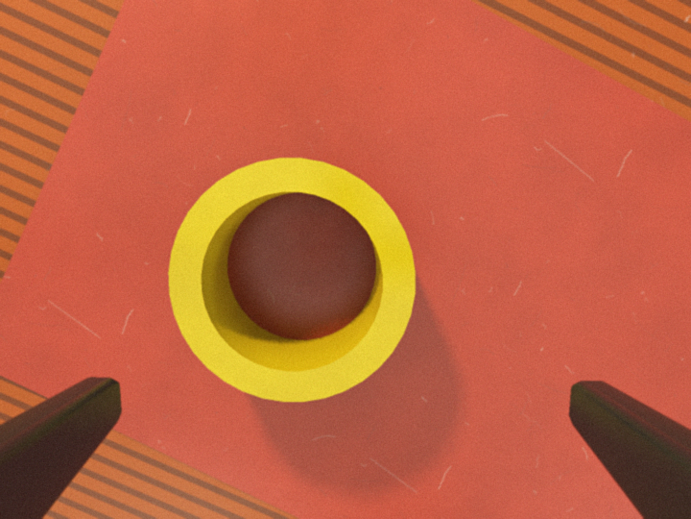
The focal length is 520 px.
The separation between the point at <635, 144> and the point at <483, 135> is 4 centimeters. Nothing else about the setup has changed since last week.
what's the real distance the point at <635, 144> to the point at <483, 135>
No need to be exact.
4 centimeters.
